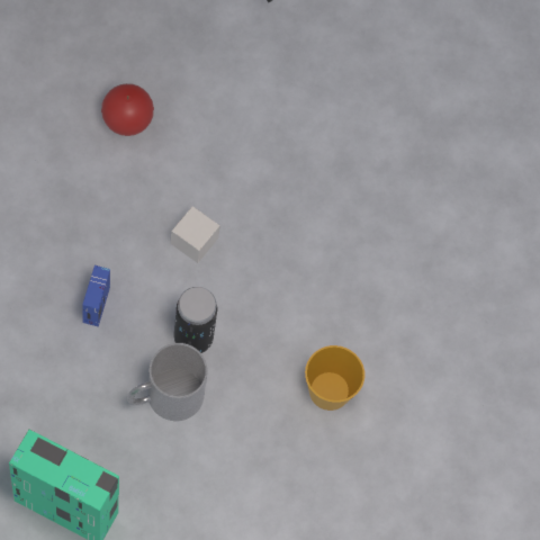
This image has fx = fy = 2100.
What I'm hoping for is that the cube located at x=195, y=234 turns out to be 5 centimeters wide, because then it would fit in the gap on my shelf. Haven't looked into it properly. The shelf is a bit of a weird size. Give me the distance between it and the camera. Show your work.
Physical size ≈ 6.3 cm
Endpoints: (179, 221), (210, 246)
Size in pixels = √((210 − 179)² + (246 − 221)²) = 40 px
Distance from the camera = focal length × physical size / size in pixels = 2100 × 6.3 / 40 = 330.8 cm
